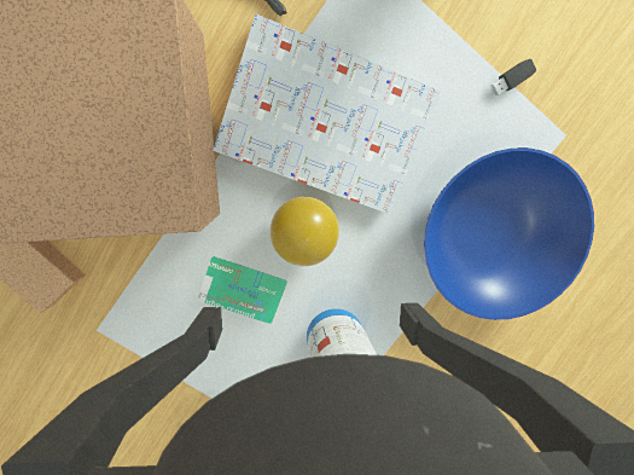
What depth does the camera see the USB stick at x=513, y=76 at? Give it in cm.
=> ~31.7 centimetres.
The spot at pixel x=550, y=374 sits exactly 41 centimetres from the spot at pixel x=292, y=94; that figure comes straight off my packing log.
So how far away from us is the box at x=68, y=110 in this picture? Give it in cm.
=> ~18.6 centimetres.
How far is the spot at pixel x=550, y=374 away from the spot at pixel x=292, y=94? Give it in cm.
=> 41 centimetres.
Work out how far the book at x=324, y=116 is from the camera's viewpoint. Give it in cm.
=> ~27.1 centimetres.
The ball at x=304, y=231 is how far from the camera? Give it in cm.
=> ~24.5 centimetres.
